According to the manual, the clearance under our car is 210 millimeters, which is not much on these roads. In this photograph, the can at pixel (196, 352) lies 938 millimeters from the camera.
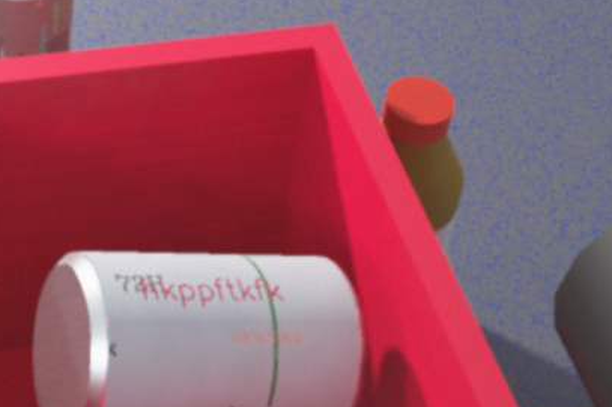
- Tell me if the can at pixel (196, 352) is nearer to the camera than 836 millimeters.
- No.
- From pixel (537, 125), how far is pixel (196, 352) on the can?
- Approx. 509 millimeters.
